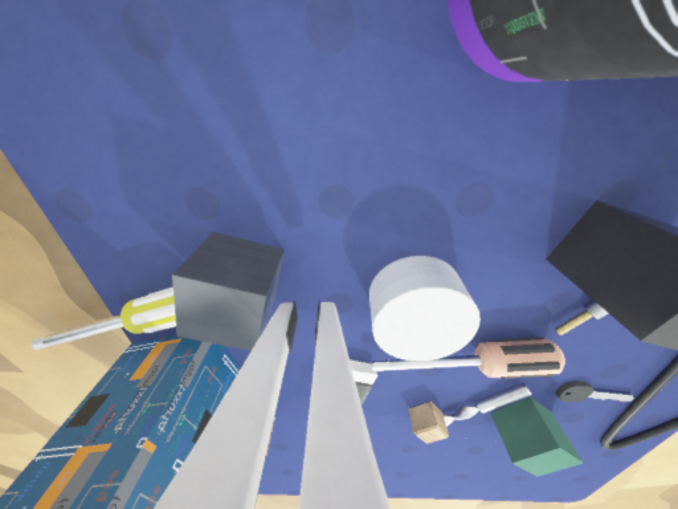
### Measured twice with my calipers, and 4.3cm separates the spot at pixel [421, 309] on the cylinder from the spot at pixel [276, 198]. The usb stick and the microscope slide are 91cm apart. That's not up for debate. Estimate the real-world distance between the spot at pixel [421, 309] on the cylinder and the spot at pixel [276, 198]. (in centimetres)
4.3 cm

